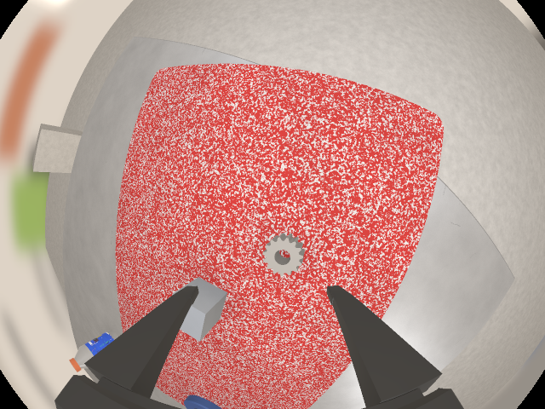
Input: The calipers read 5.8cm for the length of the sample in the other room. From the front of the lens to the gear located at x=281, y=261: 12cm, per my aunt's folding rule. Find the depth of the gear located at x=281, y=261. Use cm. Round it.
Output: 12cm, going by the figure you gave.
